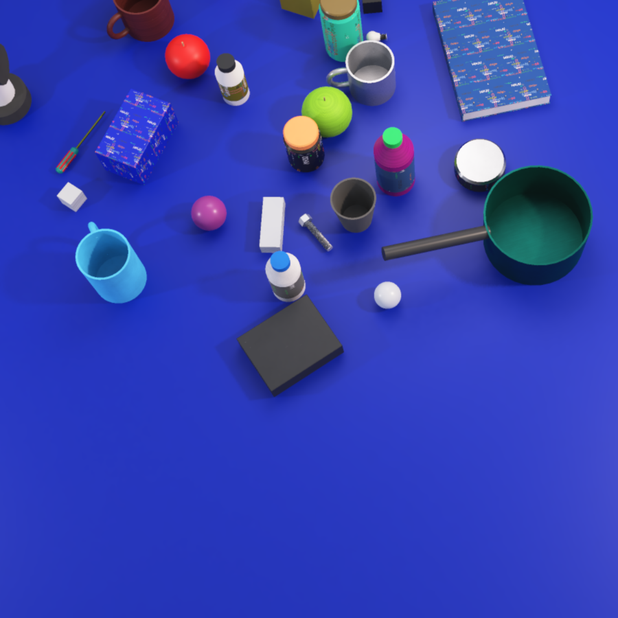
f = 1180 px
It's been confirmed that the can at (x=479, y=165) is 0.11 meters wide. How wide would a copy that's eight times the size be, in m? 0.88 meters
